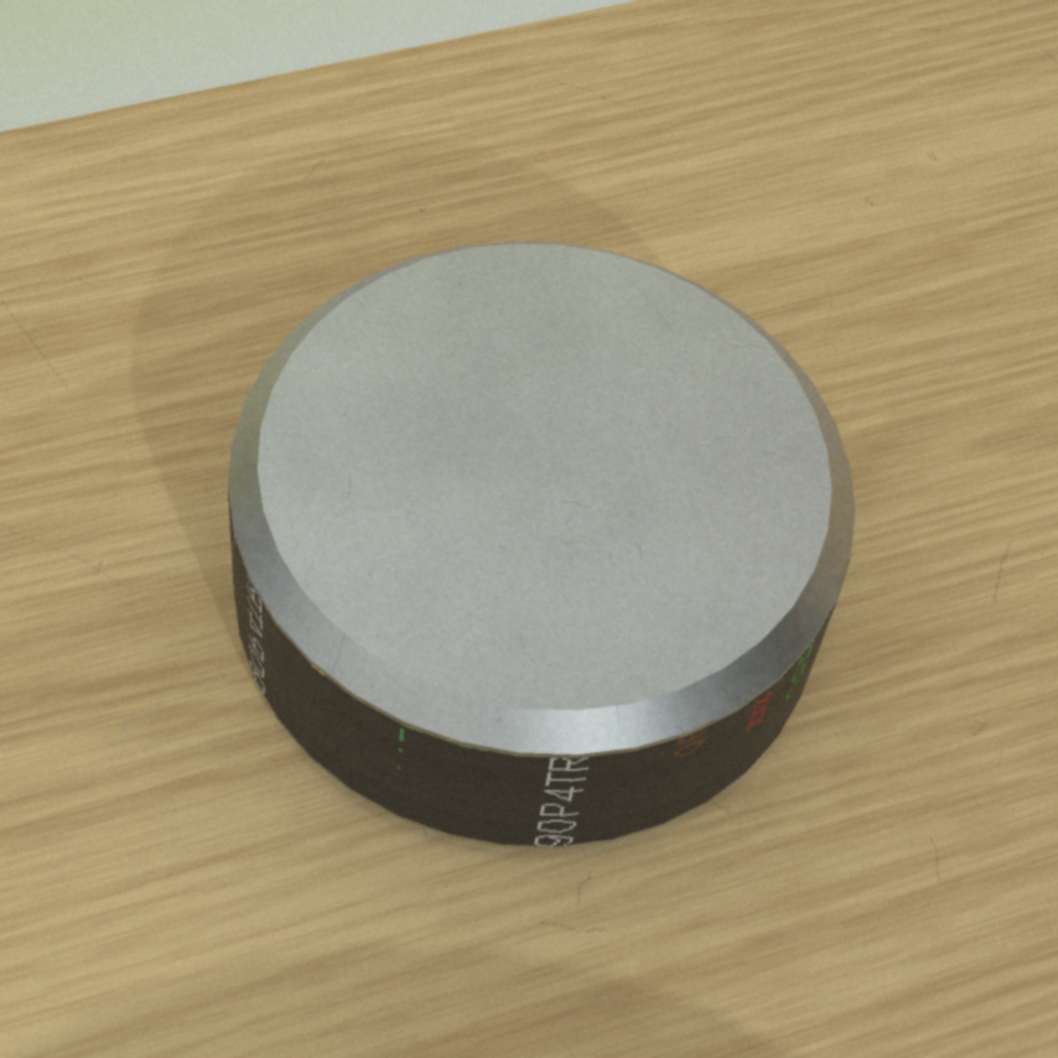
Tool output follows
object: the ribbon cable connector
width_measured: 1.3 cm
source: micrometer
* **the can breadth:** 8.3 cm
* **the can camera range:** 27.9 cm
